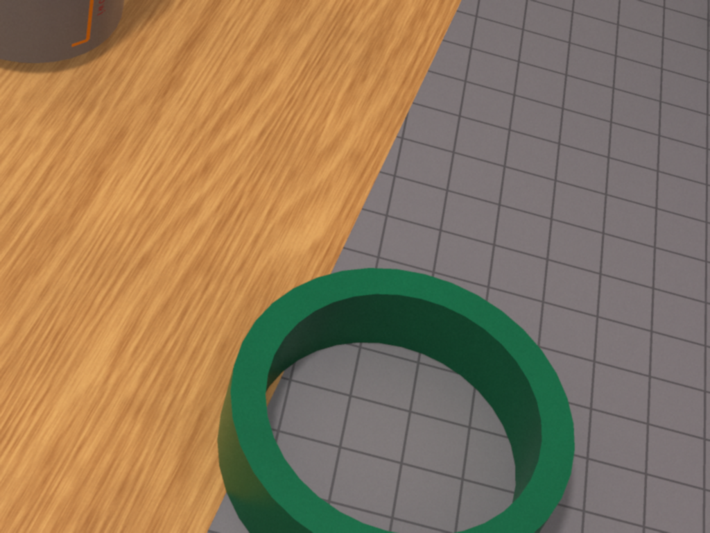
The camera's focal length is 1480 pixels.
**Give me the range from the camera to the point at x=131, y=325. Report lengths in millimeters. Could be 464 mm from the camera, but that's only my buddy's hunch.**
422 mm.

